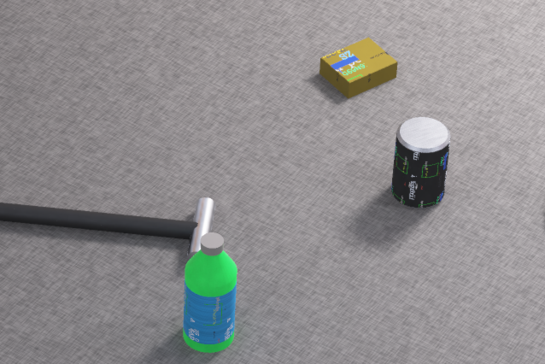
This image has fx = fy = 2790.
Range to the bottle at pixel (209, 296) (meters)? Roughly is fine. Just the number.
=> 3.6
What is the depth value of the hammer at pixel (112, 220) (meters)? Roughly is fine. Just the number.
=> 3.8
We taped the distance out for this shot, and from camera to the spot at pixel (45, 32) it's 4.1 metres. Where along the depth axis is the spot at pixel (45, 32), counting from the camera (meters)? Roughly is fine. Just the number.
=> 4.1
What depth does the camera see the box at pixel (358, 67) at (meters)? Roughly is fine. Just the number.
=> 4
